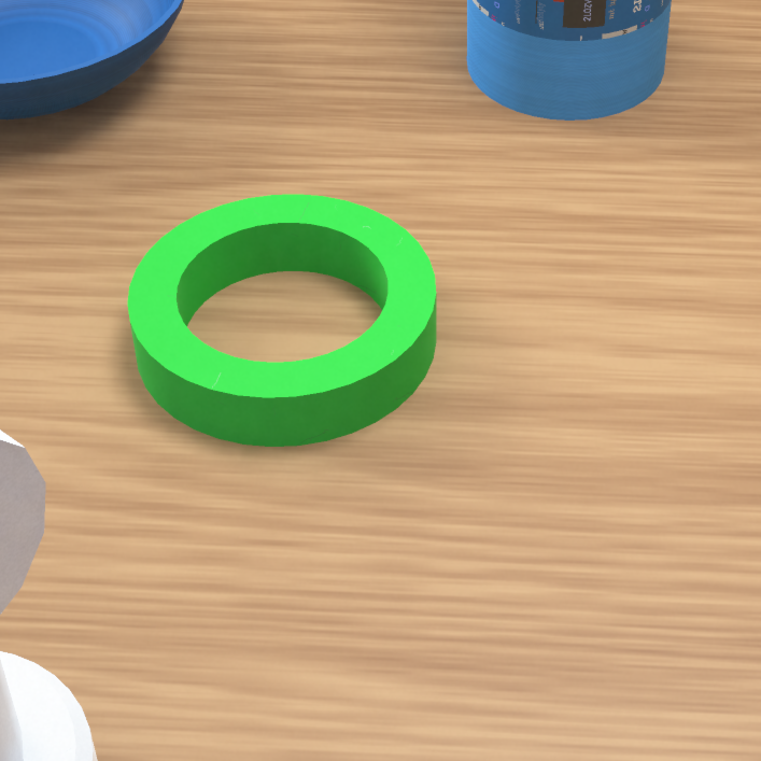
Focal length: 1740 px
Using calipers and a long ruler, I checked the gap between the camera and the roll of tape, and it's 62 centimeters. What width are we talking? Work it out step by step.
Distance from the camera = 62.0 cm (as stated)
Edges: (131, 328), (435, 312)
Size in pixels = sqrt((435 - 131)^2 + (328 - 312)^2) = 304 px
Physical size = distance from the camera * size in pixels / focal length = 62.0 * 304 / 1740 = 10.8 cm
